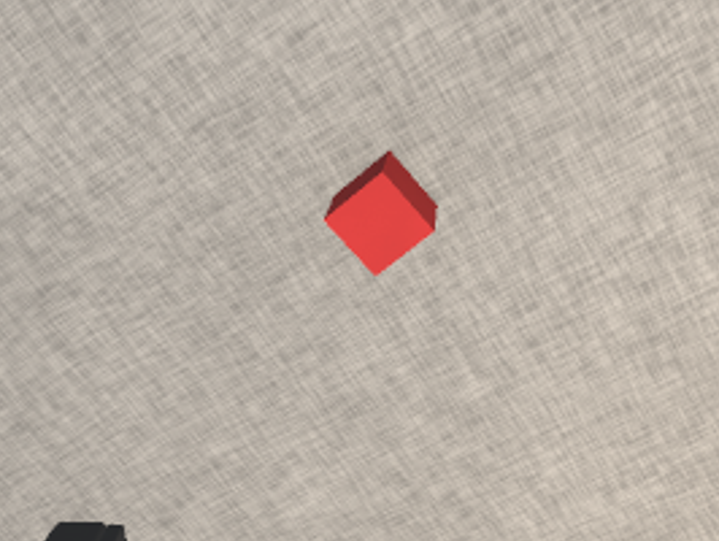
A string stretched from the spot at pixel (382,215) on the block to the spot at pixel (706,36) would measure 0.138 m.
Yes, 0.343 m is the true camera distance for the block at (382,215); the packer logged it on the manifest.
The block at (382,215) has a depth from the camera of 0.343 m.
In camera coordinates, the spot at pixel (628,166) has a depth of 0.354 m.
